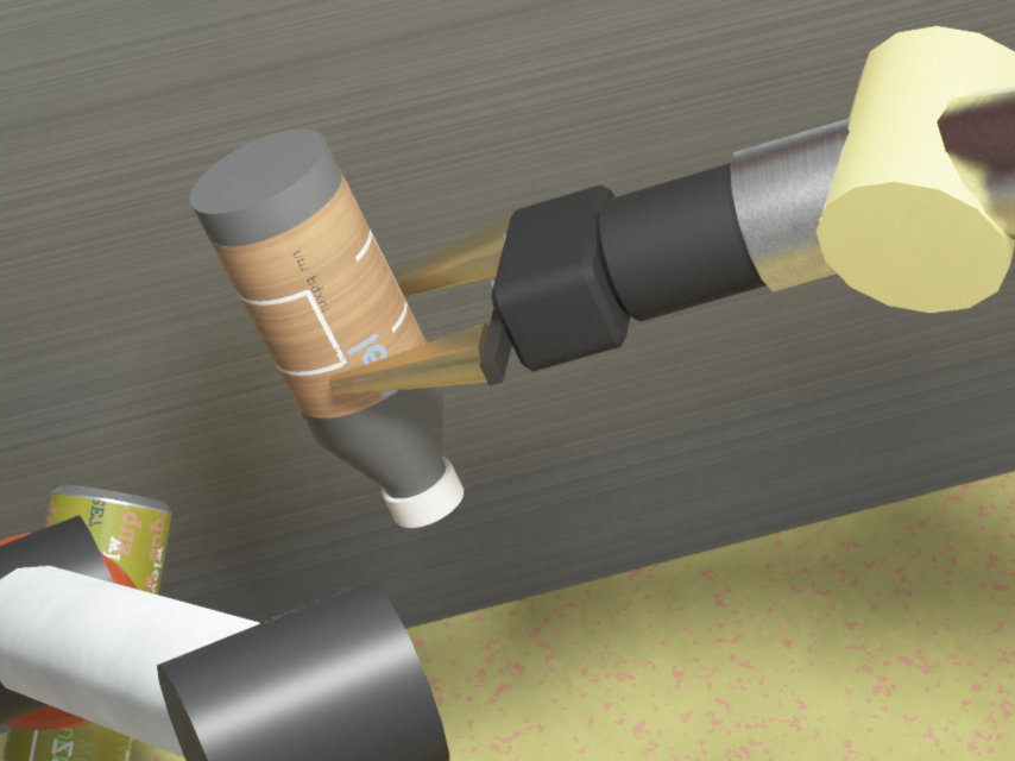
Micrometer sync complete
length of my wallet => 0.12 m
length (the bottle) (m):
0.17
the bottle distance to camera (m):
1.39
